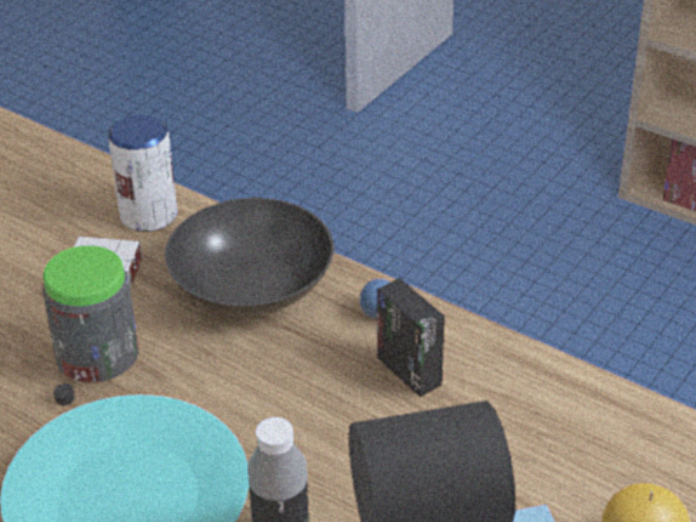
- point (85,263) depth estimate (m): 1.4
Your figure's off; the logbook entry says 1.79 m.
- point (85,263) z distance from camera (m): 1.79
